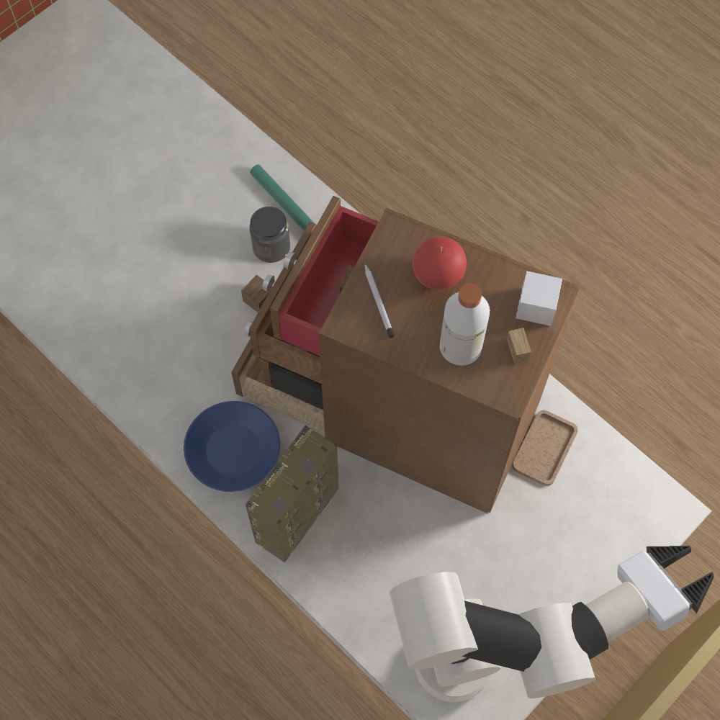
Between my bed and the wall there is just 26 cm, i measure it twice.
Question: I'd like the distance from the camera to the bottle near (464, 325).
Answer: around 163 cm

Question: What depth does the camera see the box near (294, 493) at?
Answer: around 189 cm

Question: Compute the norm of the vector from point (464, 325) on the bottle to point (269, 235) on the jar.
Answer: around 68 cm

